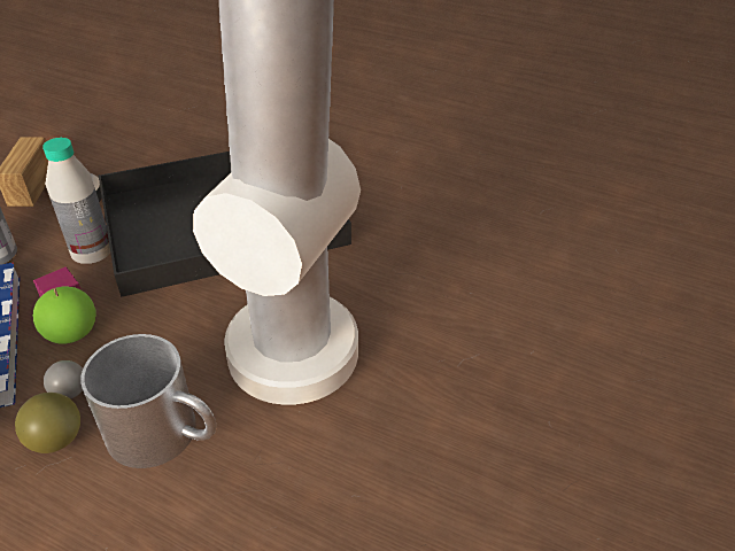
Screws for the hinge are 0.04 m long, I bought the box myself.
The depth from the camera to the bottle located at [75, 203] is 0.83 m.
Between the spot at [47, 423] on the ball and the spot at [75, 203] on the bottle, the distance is 0.29 m.
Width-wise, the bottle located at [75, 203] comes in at 0.05 m.
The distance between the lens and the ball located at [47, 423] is 0.65 m.
